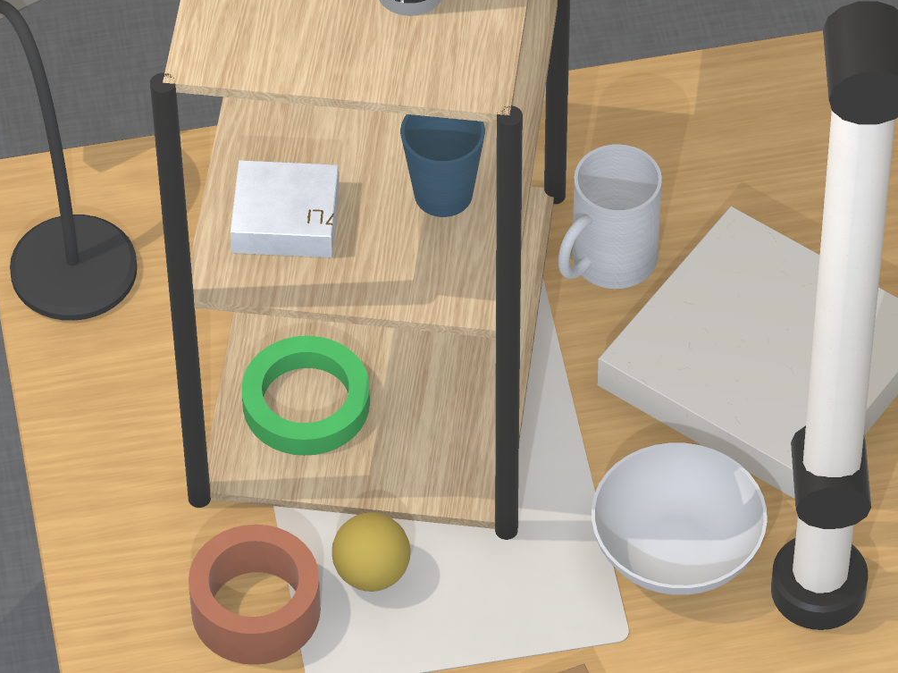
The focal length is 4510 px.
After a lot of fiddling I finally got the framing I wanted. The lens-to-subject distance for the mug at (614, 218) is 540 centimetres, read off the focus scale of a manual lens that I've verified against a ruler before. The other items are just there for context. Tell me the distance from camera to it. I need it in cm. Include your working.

Distance ≈ 540.0 cm (given)
There's nothing to calculate: the depth is 540.0 cm.
